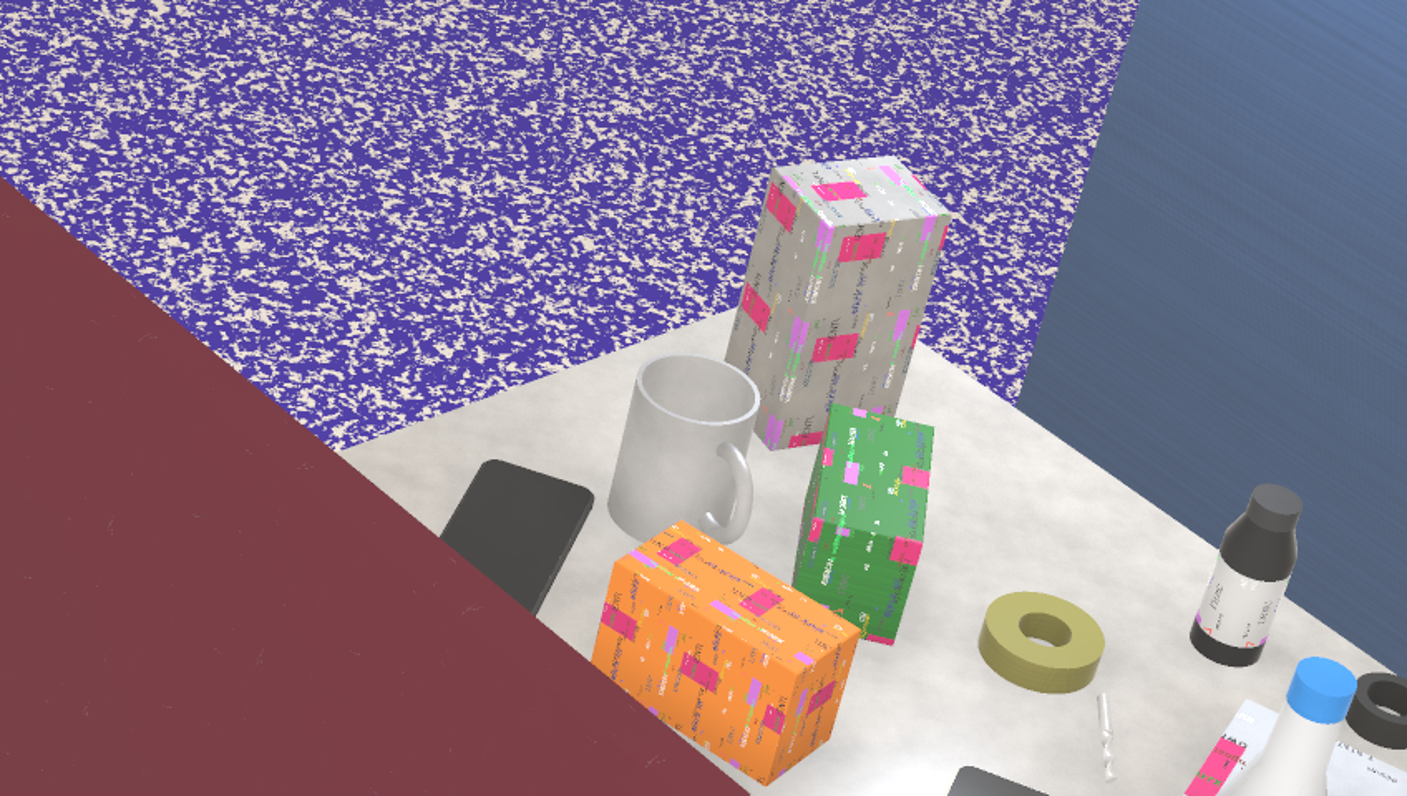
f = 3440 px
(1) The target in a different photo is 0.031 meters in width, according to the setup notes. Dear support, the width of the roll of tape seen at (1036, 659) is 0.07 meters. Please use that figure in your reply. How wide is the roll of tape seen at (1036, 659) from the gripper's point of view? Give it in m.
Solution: 0.07 meters
